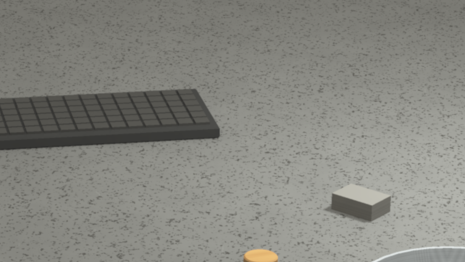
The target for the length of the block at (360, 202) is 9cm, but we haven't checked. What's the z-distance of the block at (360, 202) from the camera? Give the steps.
True size ≈ 6.2 cm
Opposite edges: (332, 193), (390, 211)
Apparent size = √((390 − 332)² + (211 − 193)²) = 61 px
Focal length ≈ 2200 px
Depth = focal length × true size ÷ apparent size = 2200 × 6.2 ÷ 61 = 223.6 cm
